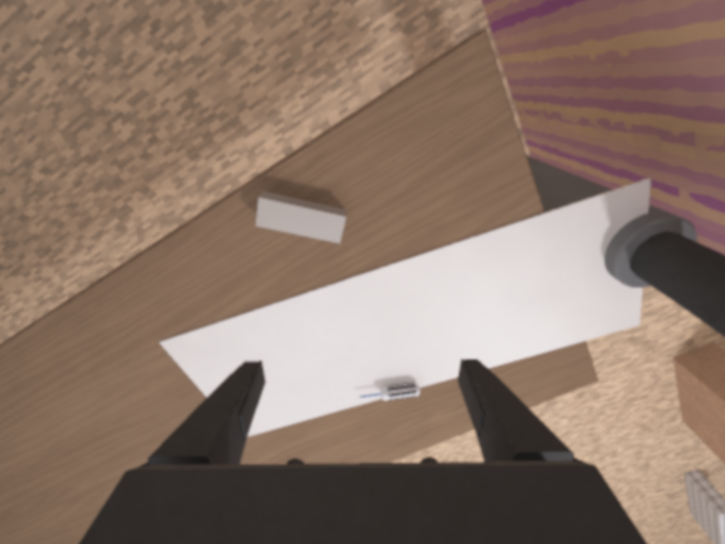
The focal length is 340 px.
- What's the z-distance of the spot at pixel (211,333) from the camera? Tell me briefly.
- Close to 43.2 cm.
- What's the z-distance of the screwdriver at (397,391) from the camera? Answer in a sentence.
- I'd say 47.7 cm.
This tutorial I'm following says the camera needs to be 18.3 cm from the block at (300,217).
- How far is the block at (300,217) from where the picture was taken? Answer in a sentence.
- It's about 34.3 cm away.
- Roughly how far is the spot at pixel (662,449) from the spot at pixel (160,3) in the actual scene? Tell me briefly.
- Estimated: 266.1 cm.
